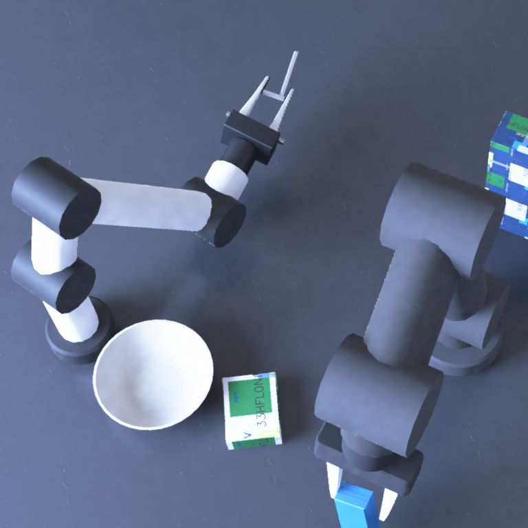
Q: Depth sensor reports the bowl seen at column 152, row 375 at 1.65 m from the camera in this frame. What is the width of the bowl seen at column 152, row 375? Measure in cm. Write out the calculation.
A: Depth ≈ 165.0 cm (as stated)
Edges: (111, 416), (194, 333)
Span in the image = √((194 - 111)² + (416 - 333)²) = 117 px
Focal length ≈ 1230 px
True span = depth · span in the image / focal length = 165.0 · 117 / 1230 = 15.7 cm
